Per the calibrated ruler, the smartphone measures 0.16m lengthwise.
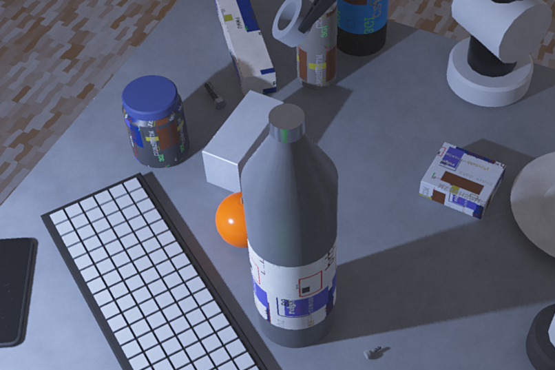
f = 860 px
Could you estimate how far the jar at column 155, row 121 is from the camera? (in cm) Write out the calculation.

Real size ≈ 11.4 cm
Edge pixels: (144, 75), (167, 166)
Size in the image = √((167 - 144)² + (166 - 75)²) = 94 px
Depth = focal length × real size / size in the image = 860 × 11.4 / 94 = 104.3 cm
